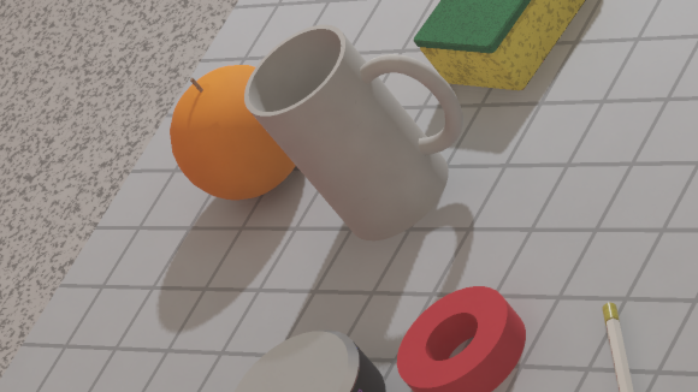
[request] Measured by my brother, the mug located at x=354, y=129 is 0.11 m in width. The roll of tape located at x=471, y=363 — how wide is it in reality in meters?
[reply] In reality, the roll of tape located at x=471, y=363 is 0.06 m wide.
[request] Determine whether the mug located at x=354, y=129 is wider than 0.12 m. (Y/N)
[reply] N.
